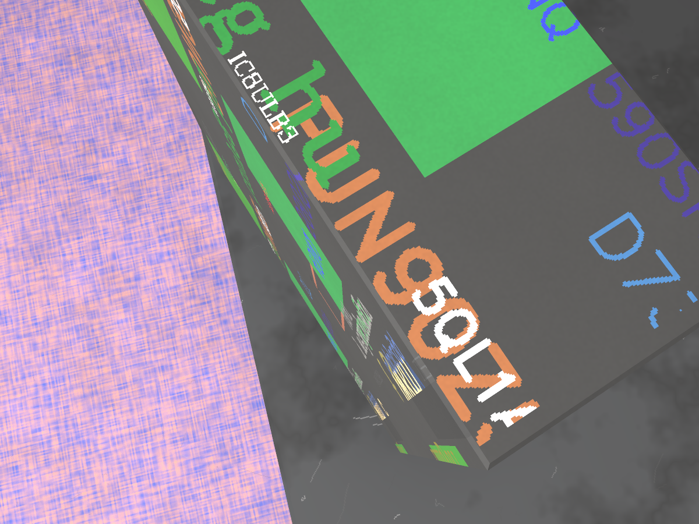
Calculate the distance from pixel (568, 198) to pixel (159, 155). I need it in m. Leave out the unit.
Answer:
0.951
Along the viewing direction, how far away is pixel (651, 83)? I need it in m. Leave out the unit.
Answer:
0.355
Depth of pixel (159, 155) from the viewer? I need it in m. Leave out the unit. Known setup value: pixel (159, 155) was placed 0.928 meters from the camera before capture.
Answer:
0.928
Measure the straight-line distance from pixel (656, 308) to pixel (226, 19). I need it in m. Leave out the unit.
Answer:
0.079
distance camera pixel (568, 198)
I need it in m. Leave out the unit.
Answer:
0.109
